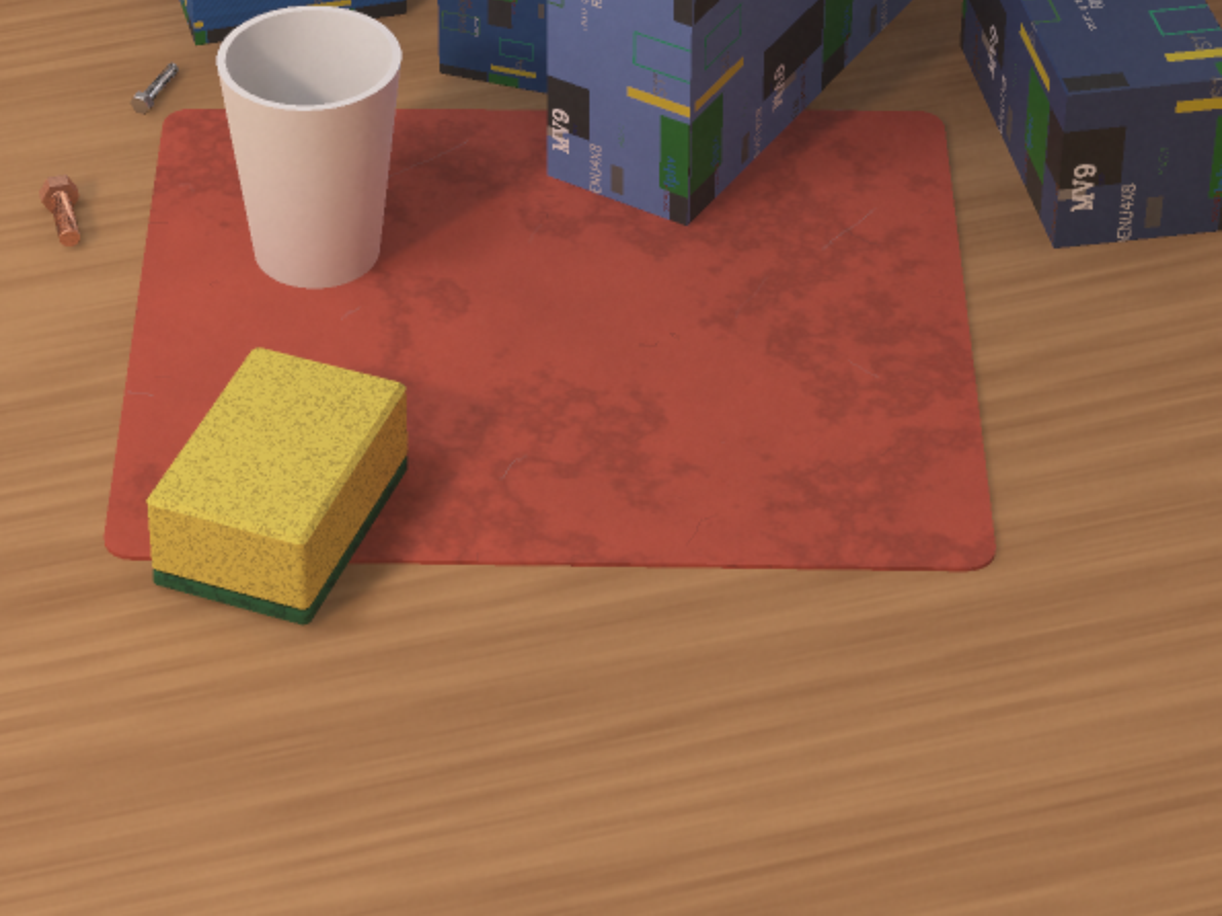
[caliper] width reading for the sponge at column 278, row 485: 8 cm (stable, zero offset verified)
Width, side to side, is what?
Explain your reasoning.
True size ≈ 8.0 cm (your figure)
So the width is 8.0 cm.
